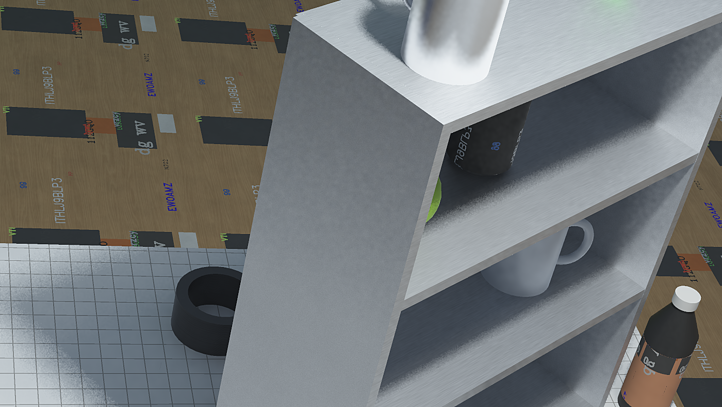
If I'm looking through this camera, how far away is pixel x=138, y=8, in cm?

360

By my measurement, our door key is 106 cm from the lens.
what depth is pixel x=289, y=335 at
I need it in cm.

144

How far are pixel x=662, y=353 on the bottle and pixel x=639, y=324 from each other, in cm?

125

